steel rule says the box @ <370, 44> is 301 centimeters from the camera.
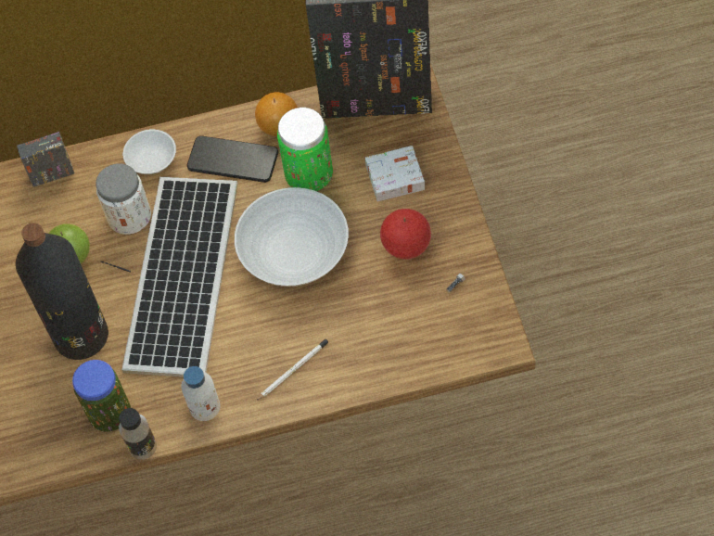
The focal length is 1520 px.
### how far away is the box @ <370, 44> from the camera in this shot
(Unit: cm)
301 centimeters

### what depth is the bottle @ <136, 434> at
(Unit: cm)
Roughly 277 centimeters

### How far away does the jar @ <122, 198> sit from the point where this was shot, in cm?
Roughly 300 centimeters

